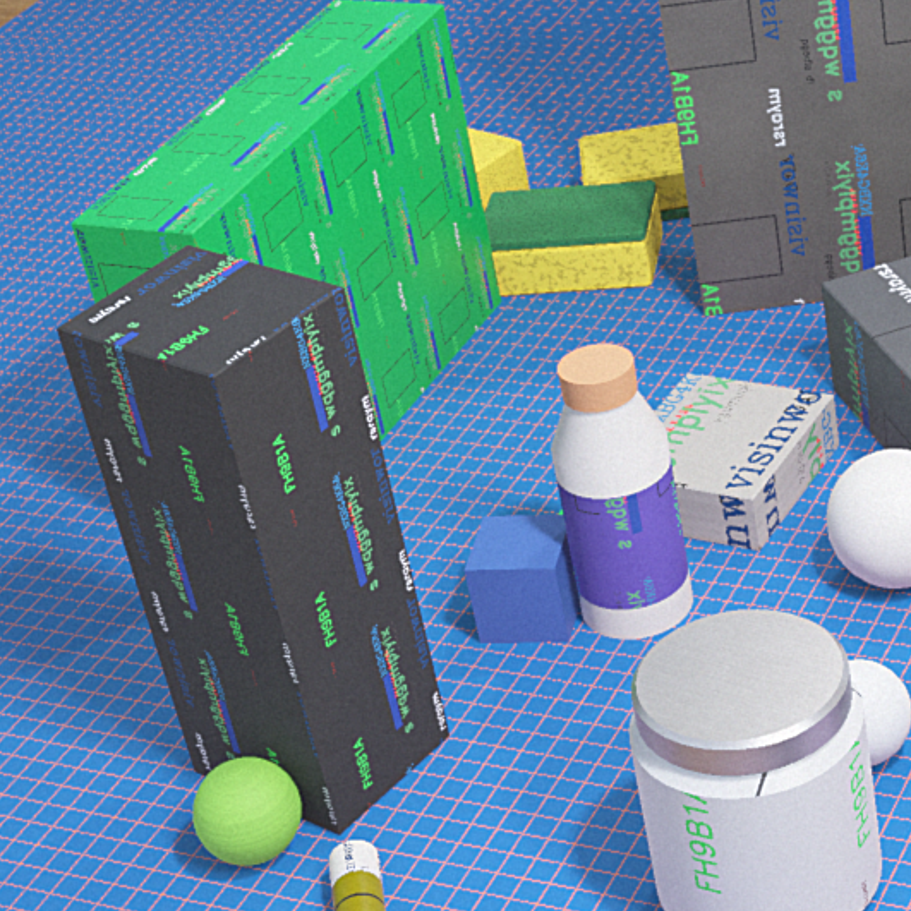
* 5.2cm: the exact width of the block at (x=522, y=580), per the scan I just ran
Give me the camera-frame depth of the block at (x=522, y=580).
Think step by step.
Actual size = 5.2 cm (as stated)
Edges: (467, 581), (574, 577)
Apparent size = √((574 − 467)² + (581 − 577)²) = 107 px
Focal length ≈ 2460 px
Depth = focal length × actual size / apparent size = 2460 × 5.2 / 107 = 119.6 cm
